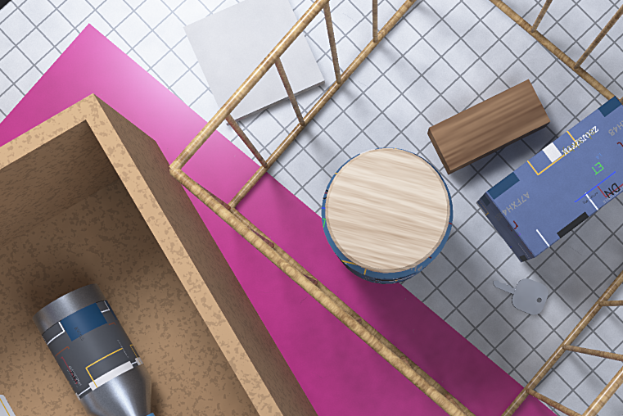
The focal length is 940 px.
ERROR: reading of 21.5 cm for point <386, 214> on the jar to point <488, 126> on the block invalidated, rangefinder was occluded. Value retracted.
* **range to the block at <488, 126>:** 74.4 cm
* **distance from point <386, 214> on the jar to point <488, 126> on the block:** 17.3 cm
